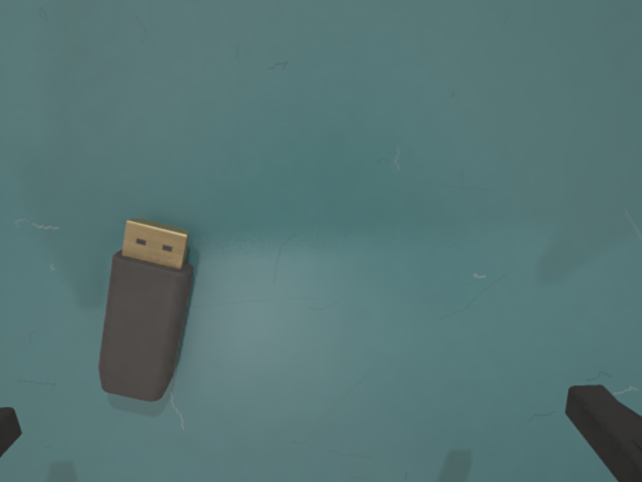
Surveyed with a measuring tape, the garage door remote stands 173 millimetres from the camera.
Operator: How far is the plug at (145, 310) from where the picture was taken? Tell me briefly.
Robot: About 102 millimetres from the camera.
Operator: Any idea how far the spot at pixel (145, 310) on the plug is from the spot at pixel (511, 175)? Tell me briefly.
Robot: ~94 millimetres
